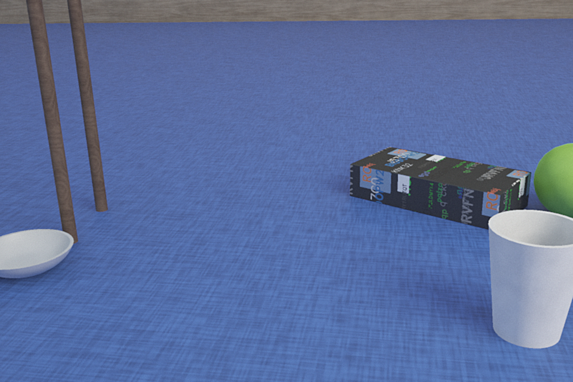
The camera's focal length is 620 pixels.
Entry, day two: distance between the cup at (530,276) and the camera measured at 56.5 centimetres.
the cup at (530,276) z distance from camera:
56.5 centimetres
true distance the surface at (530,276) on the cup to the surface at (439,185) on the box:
33.7 centimetres
